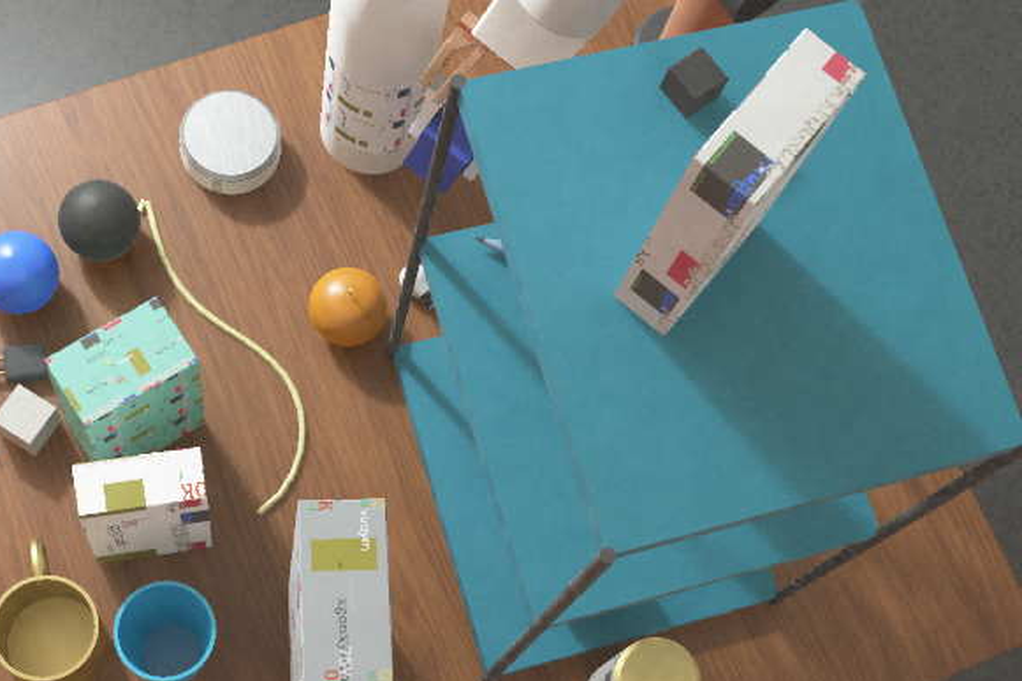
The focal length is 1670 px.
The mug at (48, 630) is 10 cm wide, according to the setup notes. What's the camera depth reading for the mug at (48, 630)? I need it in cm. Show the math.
Actual size = 10.0 cm (given)
Edge pixels: (0, 661), (84, 589)
Apparent size = √((84 - 0)² + (661 - 589)²) = 111 px
Distance = focal length · actual size / apparent size = 1670 · 10.0 / 111 = 150.5 cm
